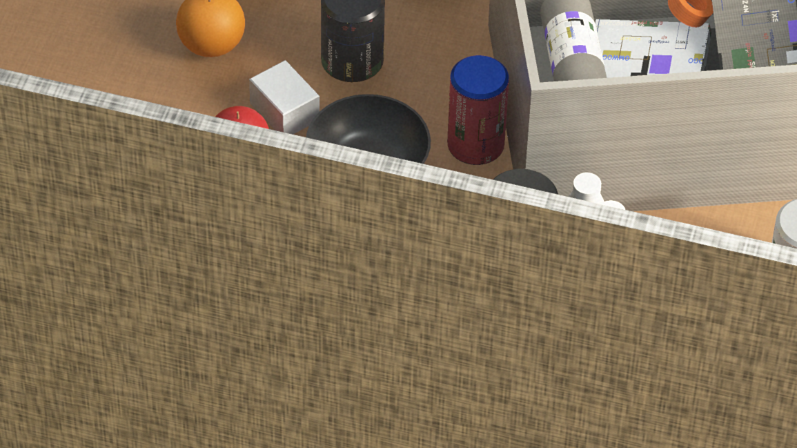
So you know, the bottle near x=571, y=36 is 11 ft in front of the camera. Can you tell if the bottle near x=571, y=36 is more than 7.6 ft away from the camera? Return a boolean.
True
